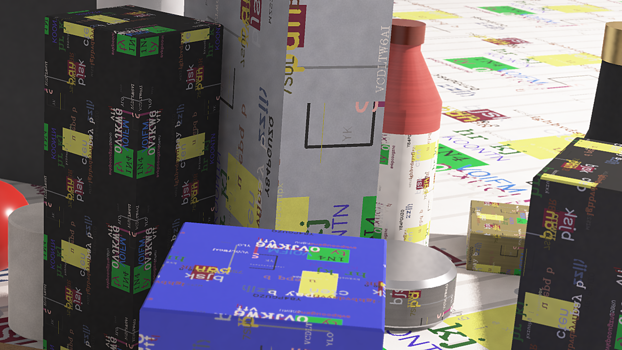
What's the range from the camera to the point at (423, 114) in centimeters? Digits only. 86.4
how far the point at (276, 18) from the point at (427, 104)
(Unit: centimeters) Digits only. 27.4
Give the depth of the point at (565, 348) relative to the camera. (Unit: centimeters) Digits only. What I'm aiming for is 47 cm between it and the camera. 46.8
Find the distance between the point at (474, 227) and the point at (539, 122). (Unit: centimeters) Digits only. 47.7
